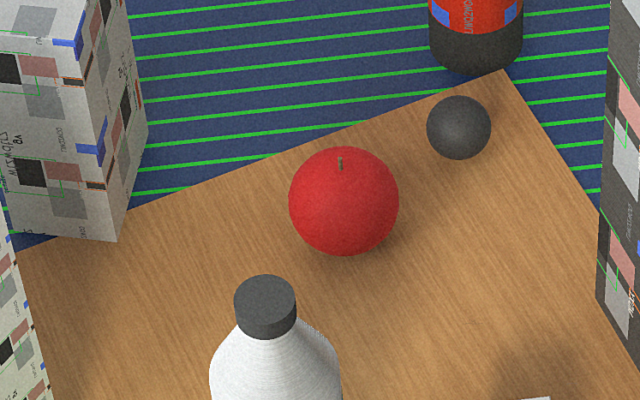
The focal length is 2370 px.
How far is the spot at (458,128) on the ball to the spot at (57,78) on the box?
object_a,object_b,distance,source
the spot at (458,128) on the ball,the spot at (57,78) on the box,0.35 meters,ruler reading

That's given as 0.35 meters.

